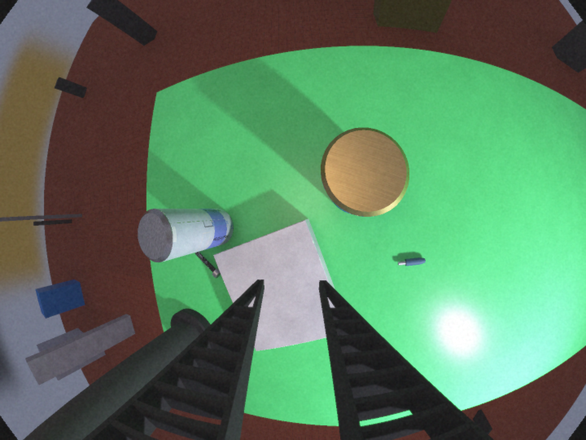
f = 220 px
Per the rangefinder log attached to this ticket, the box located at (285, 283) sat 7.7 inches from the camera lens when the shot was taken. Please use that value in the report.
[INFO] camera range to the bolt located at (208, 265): 9 inches
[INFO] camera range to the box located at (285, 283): 7.7 inches
